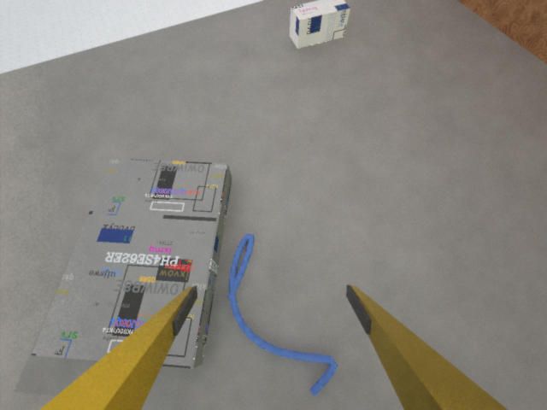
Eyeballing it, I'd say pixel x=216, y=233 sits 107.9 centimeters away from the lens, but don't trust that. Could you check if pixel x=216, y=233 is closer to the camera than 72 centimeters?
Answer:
yep
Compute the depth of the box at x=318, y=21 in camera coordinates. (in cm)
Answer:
40.4 centimeters
